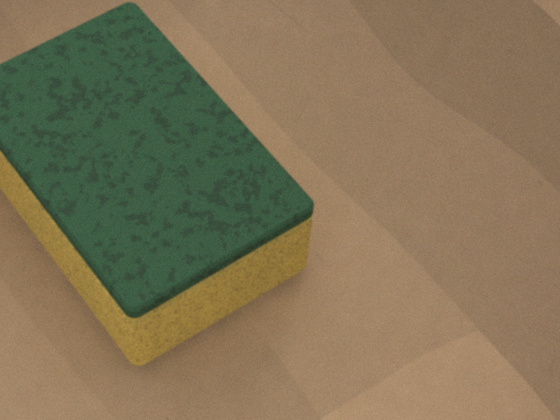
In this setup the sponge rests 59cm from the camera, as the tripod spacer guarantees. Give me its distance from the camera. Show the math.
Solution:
Distance from the camera = 59.0 cm (your figure)
No estimate is needed, so the answer is 59.0 cm.
